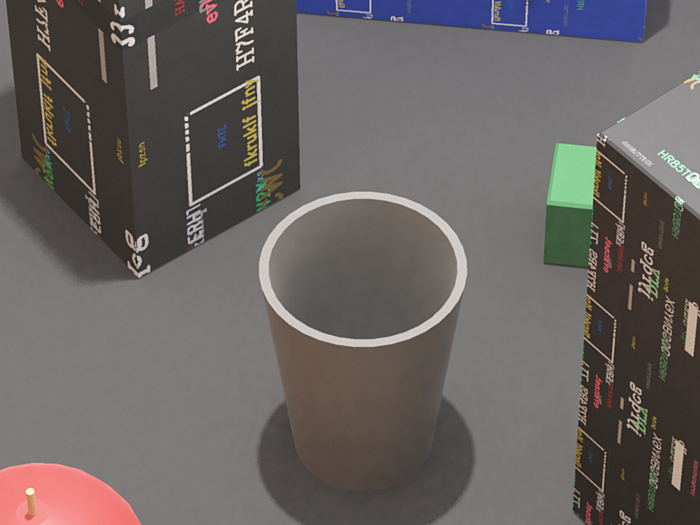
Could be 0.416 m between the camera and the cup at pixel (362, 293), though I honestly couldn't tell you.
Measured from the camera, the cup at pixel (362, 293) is 1.203 m away.
